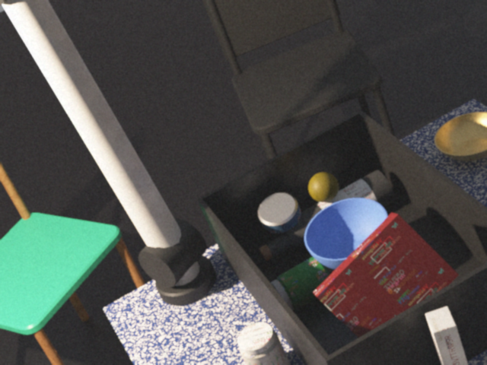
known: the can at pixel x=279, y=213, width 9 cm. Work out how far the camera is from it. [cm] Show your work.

Physical size ≈ 9.0 cm (your figure)
Endpoints: (261, 222), (298, 203)
Size in the image = √((298 − 261)² + (222 − 203)²) = 42 px
Focal length ≈ 1070 px
Depth = focal length × physical size ÷ size in the image = 1070 × 9.0 ÷ 42 = 229.3 cm
